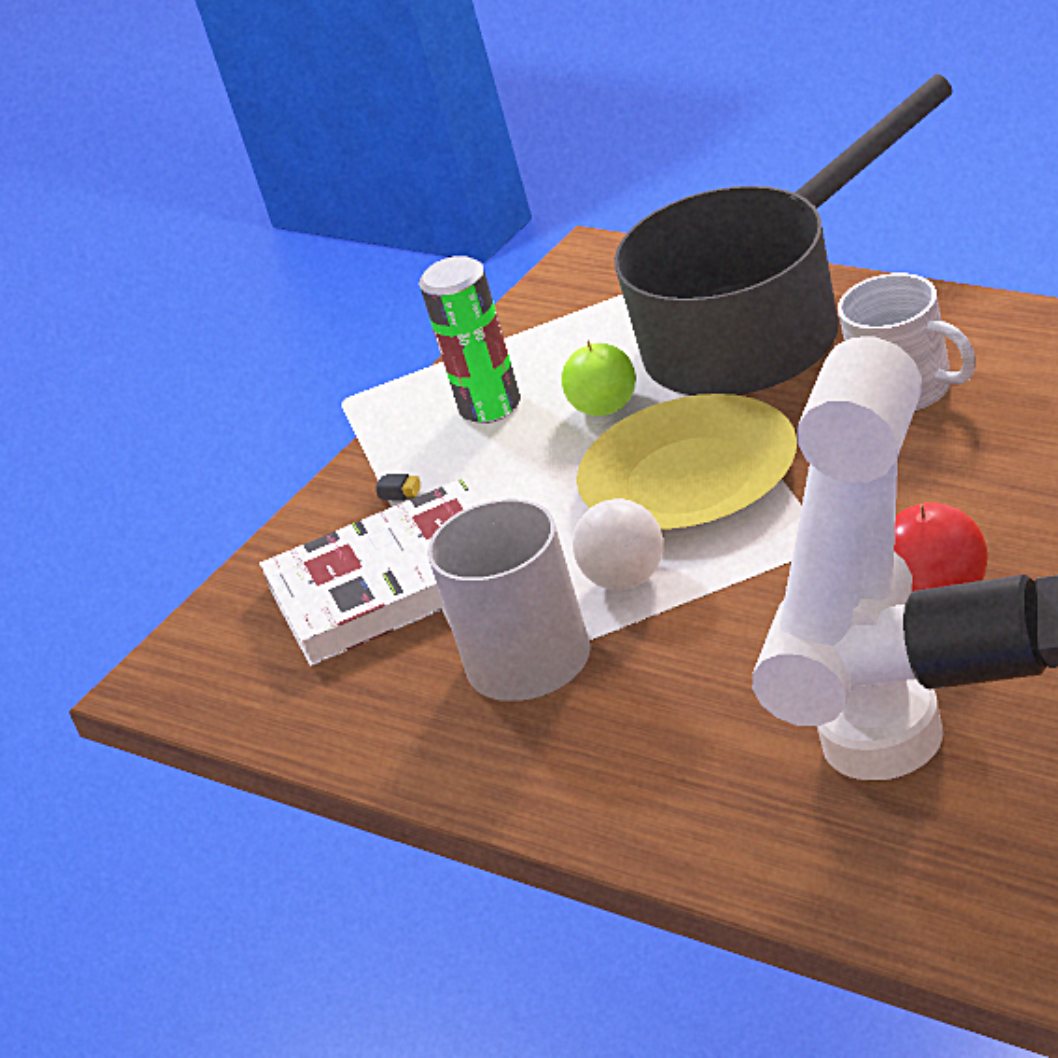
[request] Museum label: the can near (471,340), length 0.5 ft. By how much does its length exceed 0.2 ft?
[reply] It works out to 0.3 ft.
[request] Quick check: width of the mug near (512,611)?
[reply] 0.3 ft wide.
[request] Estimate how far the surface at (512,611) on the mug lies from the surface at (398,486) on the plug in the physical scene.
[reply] 1.1 ft
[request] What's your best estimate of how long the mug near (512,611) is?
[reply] It's 0.5 ft long.
